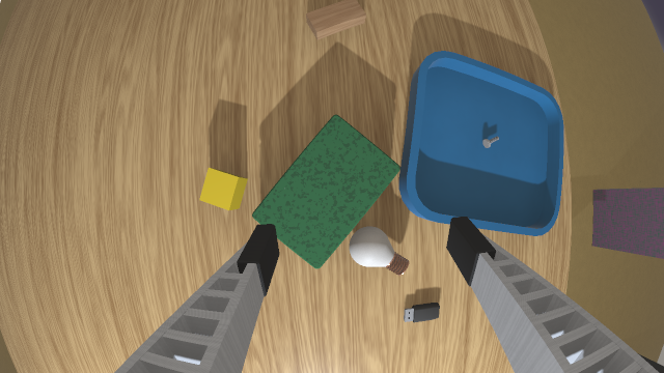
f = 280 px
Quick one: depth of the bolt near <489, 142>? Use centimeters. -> 24.4 centimeters
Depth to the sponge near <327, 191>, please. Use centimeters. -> 21.5 centimeters
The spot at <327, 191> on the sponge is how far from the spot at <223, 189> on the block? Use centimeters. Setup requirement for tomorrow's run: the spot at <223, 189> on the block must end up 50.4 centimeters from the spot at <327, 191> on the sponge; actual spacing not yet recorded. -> 8.7 centimeters
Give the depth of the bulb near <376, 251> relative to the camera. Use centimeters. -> 21.5 centimeters
